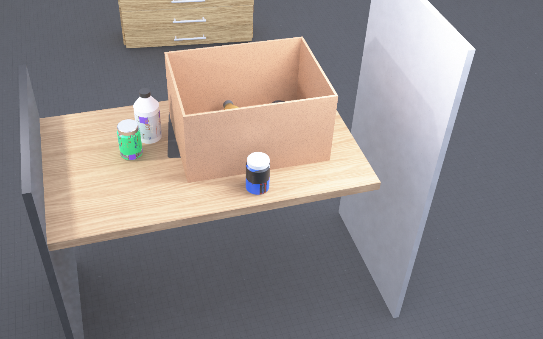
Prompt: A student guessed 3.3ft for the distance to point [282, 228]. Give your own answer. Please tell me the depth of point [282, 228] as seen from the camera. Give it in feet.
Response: Roughly 8.3ft.

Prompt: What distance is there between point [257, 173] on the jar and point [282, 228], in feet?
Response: Roughly 3ft.

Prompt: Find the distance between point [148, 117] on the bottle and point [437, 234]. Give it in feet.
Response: Roughly 4.3ft.

